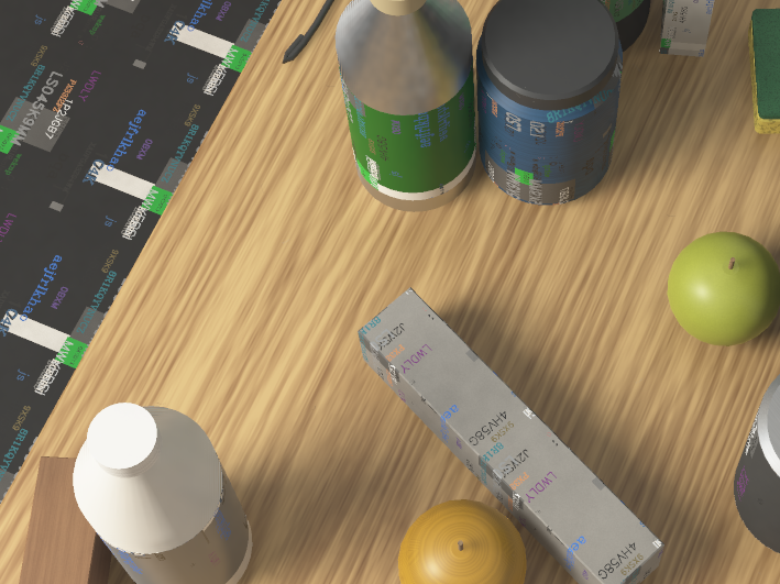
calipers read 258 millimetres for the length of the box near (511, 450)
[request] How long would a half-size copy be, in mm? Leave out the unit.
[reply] 129
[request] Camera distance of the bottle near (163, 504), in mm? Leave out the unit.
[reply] 1087
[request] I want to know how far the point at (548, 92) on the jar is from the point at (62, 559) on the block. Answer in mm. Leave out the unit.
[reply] 448
